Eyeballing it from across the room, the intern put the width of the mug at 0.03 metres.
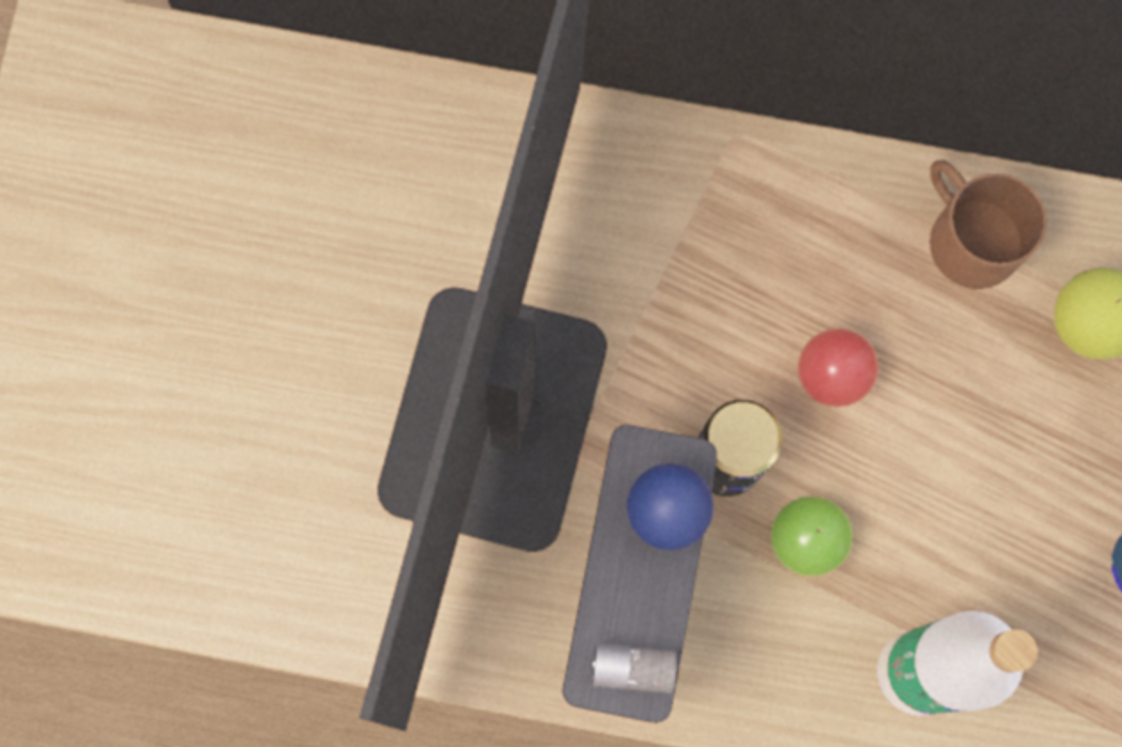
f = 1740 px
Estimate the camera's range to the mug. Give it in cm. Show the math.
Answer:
Physical size ≈ 9.9 cm
Opposite edges: (933, 224), (1046, 224)
Apparent size = 1046 − 933 = 113 px
Distance from the camera = focal length × physical size ÷ apparent size = 1740 × 9.9 ÷ 113 = 152.4 cm
